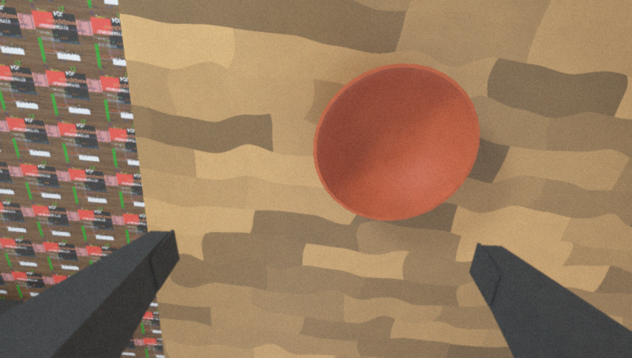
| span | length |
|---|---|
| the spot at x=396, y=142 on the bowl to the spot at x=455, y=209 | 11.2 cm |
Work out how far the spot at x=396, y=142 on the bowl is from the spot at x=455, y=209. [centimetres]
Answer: 11.2 cm
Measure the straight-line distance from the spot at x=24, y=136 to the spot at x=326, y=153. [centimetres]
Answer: About 122.7 cm
